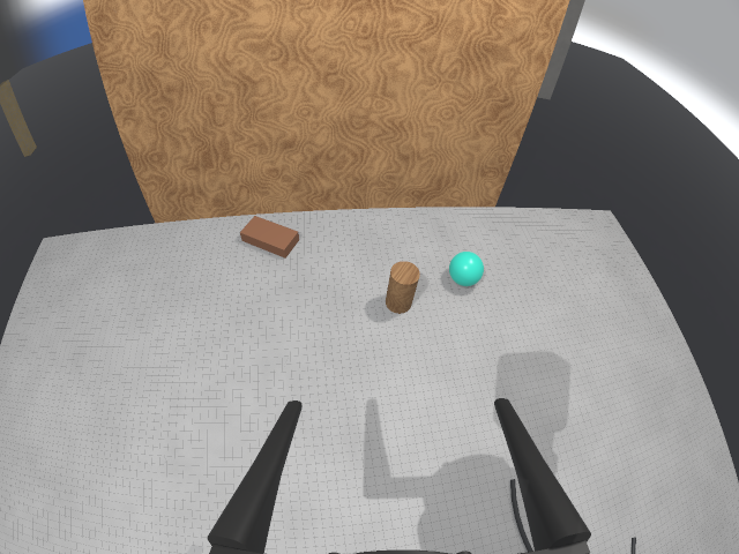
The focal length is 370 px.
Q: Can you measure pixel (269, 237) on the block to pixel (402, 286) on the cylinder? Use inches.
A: It's about 6.9in.
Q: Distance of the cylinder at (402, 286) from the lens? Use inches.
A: Somewhere near 13.9in.
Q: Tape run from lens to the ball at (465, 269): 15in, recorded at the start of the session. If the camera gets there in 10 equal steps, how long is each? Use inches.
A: It works out to 1.5in.
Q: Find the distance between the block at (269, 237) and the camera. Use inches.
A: Depth: 16.3in.
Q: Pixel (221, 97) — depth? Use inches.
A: The camera is 25.4in from pixel (221, 97).
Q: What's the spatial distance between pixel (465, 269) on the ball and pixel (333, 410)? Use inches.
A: 7.7in
